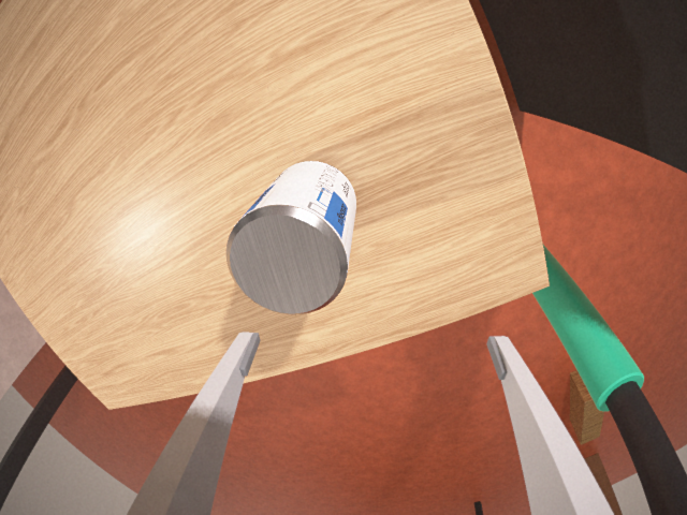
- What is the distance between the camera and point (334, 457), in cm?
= 208.1
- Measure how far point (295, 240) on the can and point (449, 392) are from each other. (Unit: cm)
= 173.7
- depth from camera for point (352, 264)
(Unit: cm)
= 32
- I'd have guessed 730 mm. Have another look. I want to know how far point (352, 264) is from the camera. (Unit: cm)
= 32
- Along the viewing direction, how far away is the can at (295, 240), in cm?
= 18.8
